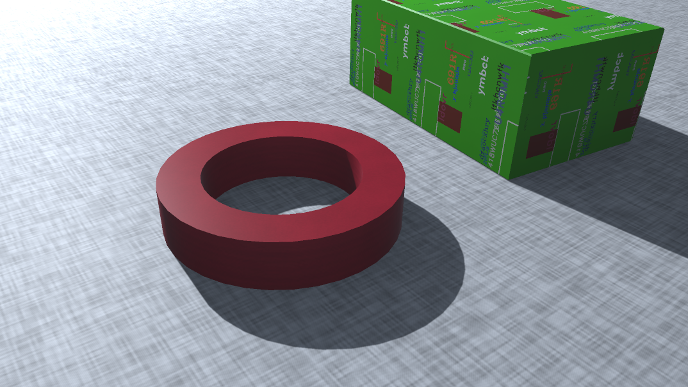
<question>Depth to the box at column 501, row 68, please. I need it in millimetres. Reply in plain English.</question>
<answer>The distance from the camera to the box at column 501, row 68 is 312 millimetres.</answer>
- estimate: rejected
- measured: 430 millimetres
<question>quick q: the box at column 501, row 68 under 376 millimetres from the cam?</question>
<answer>no</answer>
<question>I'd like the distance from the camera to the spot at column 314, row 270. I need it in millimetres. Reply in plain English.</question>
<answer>The range from the camera to the spot at column 314, row 270 is 337 millimetres.</answer>
